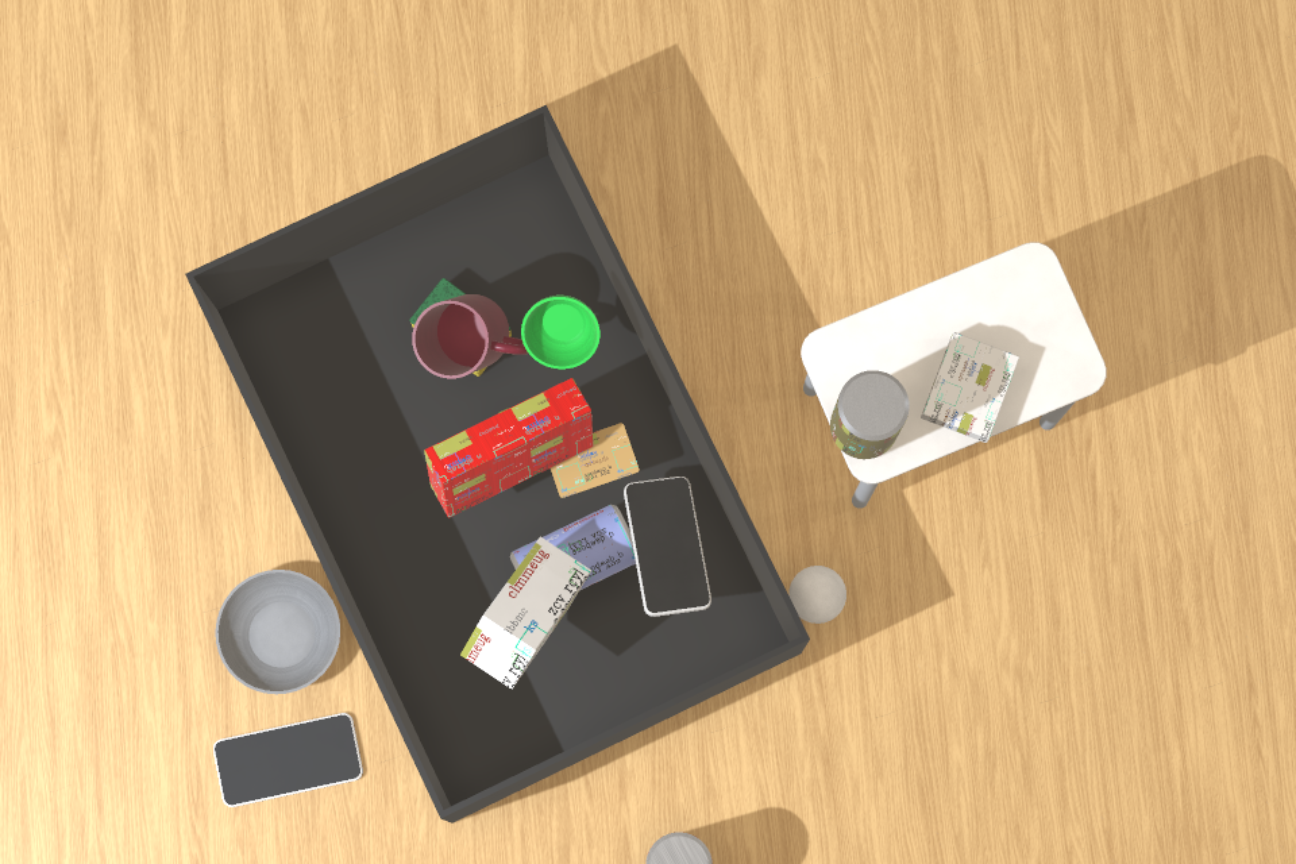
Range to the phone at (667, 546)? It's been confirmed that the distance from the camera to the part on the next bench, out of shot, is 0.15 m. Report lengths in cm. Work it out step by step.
True size: about 6.8 cm
Edge pixels: (635, 551), (700, 540)
Size in the image = sqrt((700 - 635)^2 + (551 - 540)^2) = 66 px
Focal length: about 2890 px
Distance = focal length * true size / size in the image = 2890 * 6.8 / 66 = 297.8 cm
